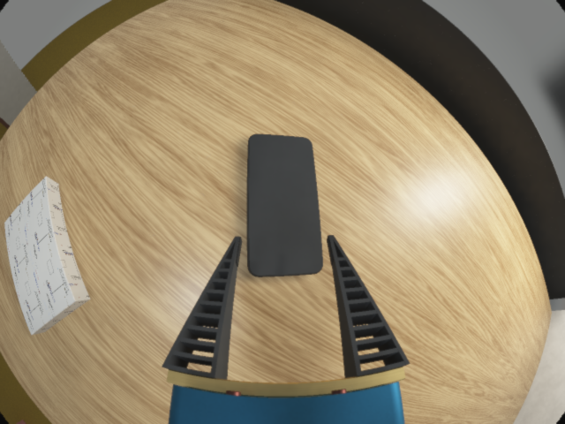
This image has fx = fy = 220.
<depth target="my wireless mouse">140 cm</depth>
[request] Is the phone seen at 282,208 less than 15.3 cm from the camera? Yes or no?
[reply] No.
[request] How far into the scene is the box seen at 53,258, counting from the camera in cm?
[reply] 12.6 cm.
